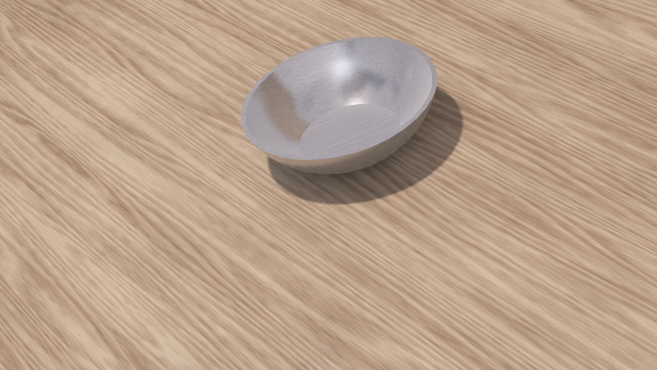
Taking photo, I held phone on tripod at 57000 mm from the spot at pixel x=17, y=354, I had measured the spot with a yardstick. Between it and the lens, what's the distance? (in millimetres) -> Roughly 635 mm. The 57000 mm figure must have the wrong number or unit.
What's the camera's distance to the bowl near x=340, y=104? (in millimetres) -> approx. 728 mm
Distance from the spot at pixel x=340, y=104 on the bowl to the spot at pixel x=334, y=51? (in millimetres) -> approx. 32 mm
